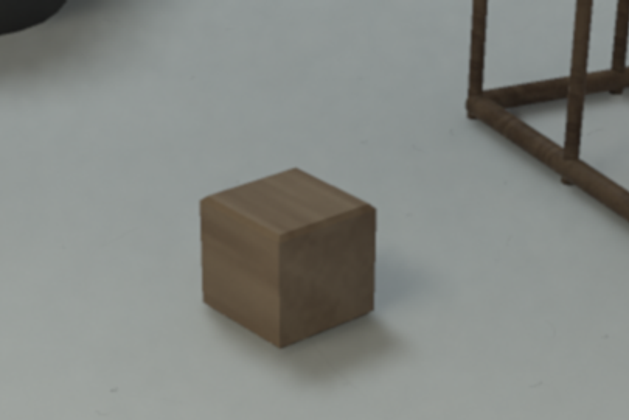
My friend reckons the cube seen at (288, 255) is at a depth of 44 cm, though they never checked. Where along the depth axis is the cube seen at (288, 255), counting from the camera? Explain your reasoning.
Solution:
Physical size ≈ 3.7 cm
Endpoints: (202, 260), (375, 255)
Apparent size = √((375 - 202)² + (260 - 255)²) = 173 px
Focal length ≈ 1720 px
Distance from the camera = focal length · physical size / apparent size = 1720 · 3.7 / 173 = 36.8 cm
